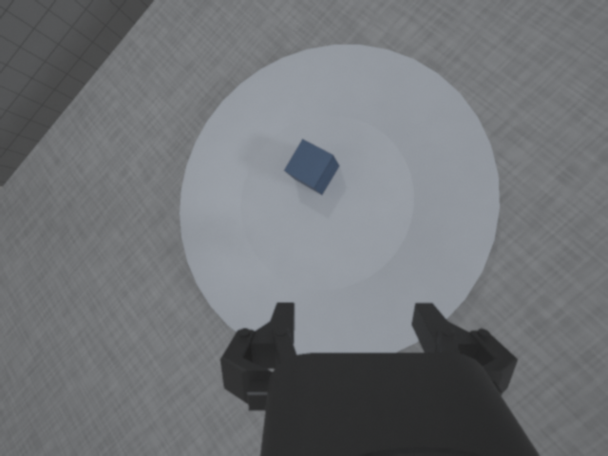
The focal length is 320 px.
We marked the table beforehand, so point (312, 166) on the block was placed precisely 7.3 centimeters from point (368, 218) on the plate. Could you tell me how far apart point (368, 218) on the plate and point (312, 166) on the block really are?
7.3 centimeters.
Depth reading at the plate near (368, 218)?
30.5 centimeters.
